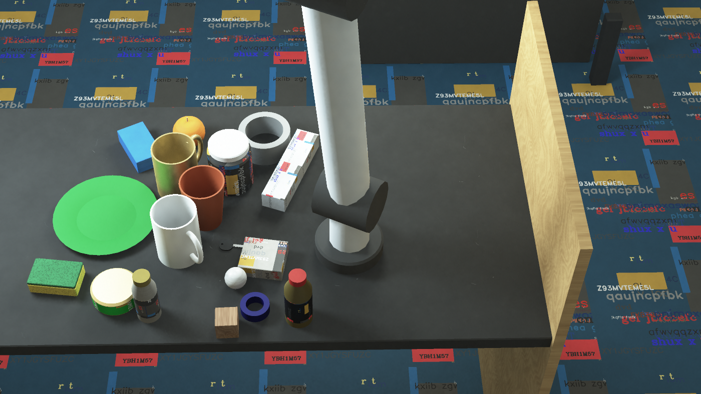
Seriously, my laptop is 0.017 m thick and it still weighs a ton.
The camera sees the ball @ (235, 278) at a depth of 1.9 m.
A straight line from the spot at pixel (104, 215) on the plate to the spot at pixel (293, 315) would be 0.4 m long.
